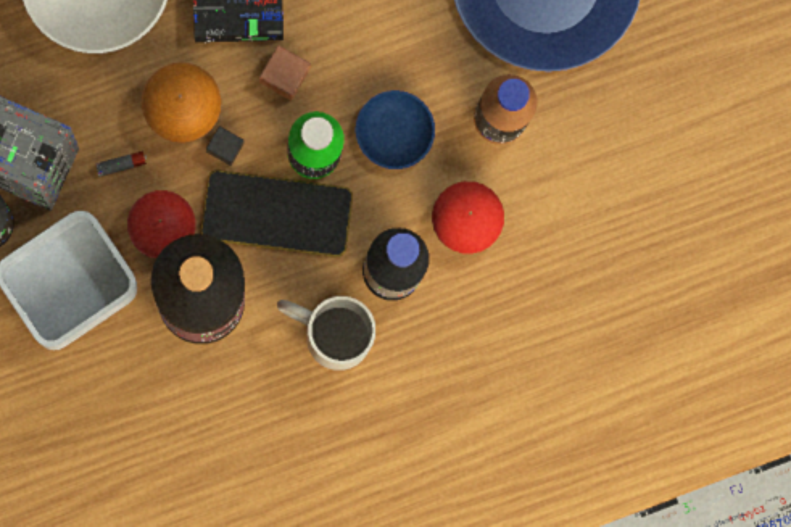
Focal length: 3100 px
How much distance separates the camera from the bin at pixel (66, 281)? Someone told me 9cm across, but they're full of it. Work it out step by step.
Physical size ~ 11.8 cm
Edges: (18, 313), (115, 247)
Size in pixels = sqrt((115 - 18)**2 + (313 - 247)**2) = 117 px
Distance = focal length * physical size / size in pixels = 3100 * 11.8 / 117 = 312.6 cm
